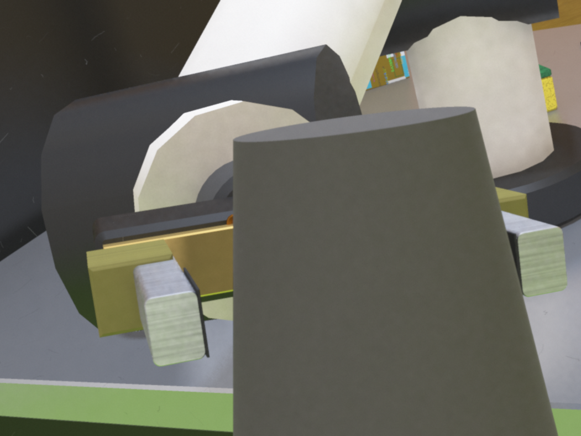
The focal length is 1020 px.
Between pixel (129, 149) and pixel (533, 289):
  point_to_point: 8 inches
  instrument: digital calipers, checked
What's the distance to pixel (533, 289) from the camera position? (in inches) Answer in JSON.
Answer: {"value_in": 9}
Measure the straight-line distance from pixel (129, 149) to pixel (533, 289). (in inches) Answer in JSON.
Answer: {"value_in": 8}
